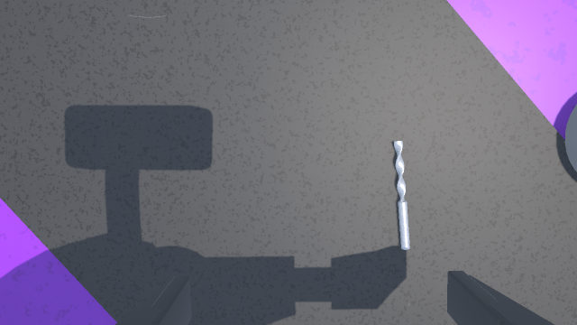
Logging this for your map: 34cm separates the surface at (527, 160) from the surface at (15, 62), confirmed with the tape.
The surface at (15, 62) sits 26.6cm from the camera.
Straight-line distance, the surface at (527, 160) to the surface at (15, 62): 34cm.
